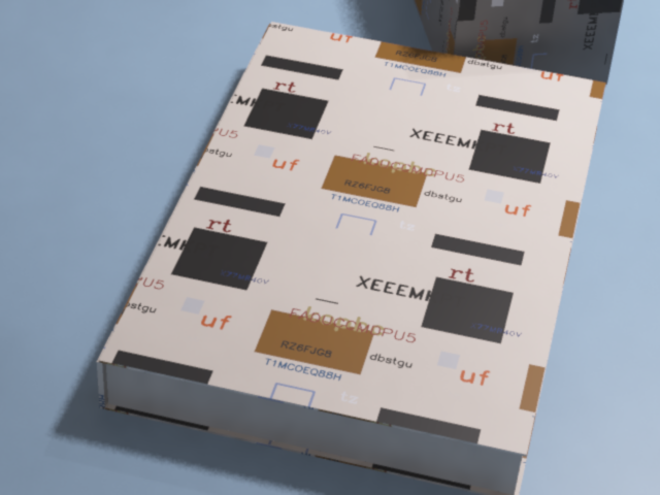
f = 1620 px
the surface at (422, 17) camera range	74.9 centimeters
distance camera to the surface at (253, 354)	55.2 centimeters
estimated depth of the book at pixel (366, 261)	59 centimeters
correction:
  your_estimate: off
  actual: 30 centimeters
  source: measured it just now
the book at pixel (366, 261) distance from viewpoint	30 centimeters
